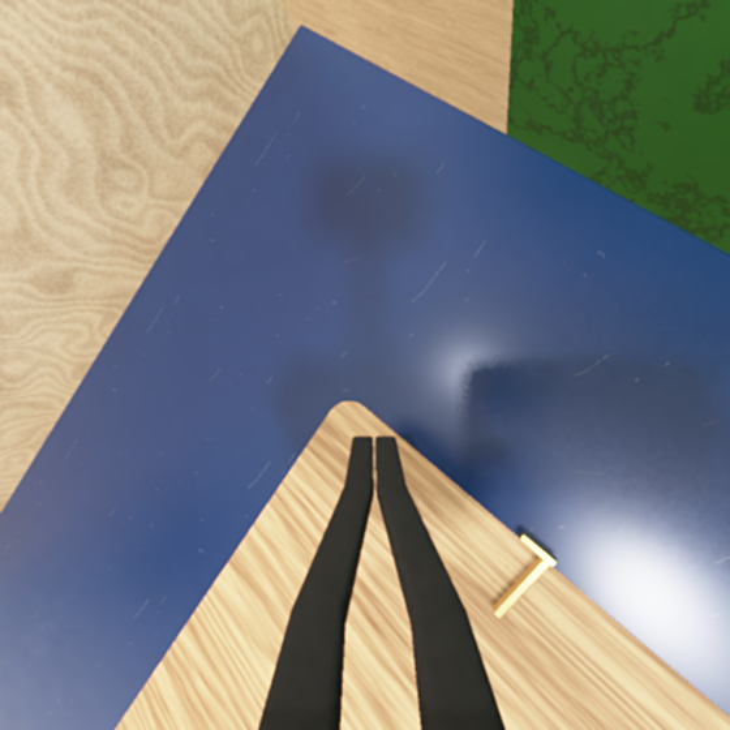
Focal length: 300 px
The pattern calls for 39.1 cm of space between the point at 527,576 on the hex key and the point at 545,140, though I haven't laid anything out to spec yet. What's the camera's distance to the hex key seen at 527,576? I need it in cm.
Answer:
13.9 cm
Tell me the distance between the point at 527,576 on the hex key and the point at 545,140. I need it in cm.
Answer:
59.6 cm
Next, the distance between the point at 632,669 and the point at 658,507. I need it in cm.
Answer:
6.8 cm
